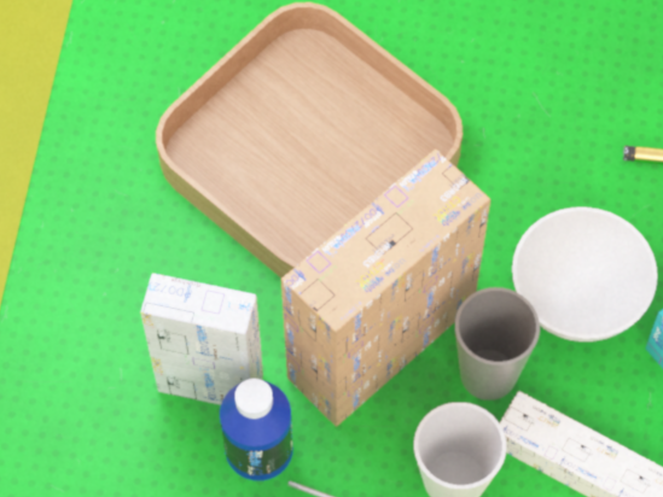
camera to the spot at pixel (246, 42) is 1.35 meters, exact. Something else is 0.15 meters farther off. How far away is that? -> 1.5 meters.
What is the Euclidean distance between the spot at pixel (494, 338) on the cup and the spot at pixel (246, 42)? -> 0.27 meters.
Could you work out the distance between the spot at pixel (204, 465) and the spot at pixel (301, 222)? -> 0.18 meters.
